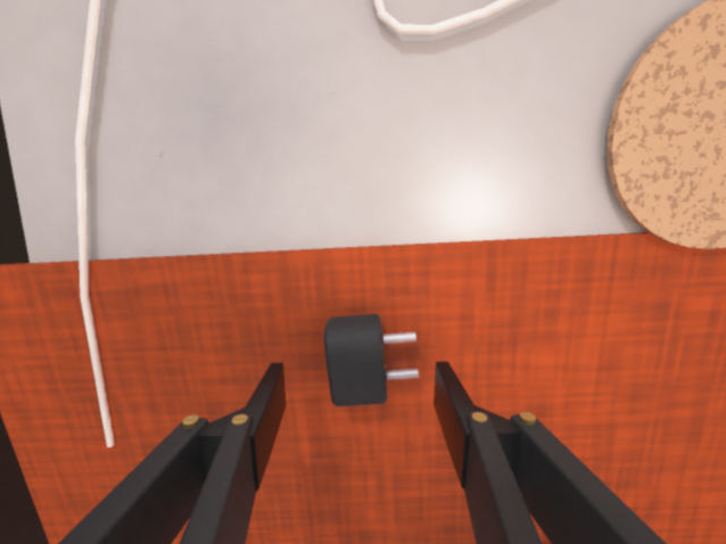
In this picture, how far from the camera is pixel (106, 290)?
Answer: 17.9 centimeters, roughly.
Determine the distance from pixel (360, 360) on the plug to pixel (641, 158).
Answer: Roughly 14.7 centimeters.
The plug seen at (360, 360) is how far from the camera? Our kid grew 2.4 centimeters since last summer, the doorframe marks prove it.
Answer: Approximately 15.7 centimeters.
